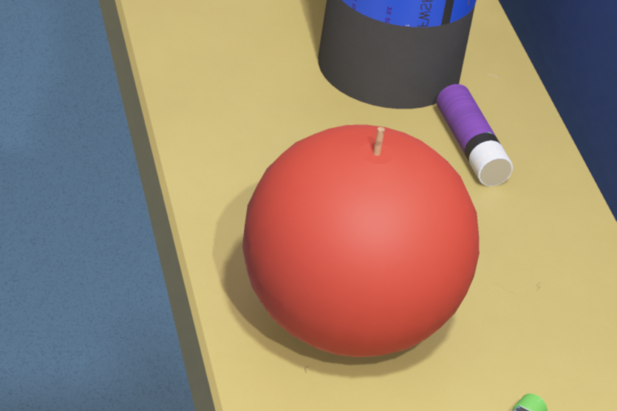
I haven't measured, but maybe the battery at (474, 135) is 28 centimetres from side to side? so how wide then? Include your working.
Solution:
Depth ≈ 90.5 cm
Opposite edges: (459, 143), (489, 126)
Span in pixels = √((489 - 459)² + (143 - 126)²) = 34 px
Focal length ≈ 2300 px
True span = depth · span in pixels / focal length = 90.5 · 34 / 2300 = 1.3 cm
